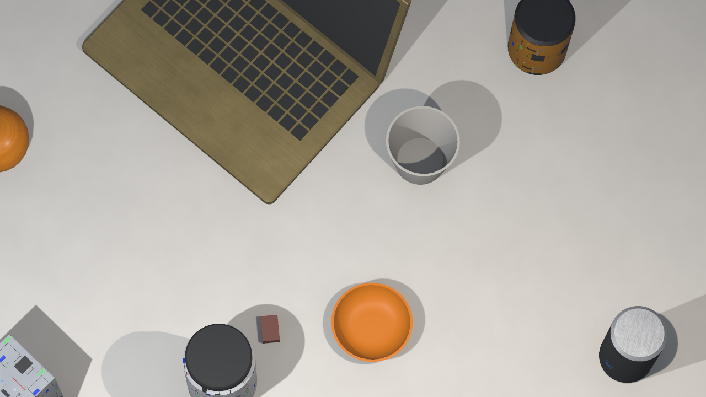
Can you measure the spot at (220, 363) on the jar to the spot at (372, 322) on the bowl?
24 centimeters
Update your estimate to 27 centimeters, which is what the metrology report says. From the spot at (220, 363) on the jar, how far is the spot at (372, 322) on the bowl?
27 centimeters
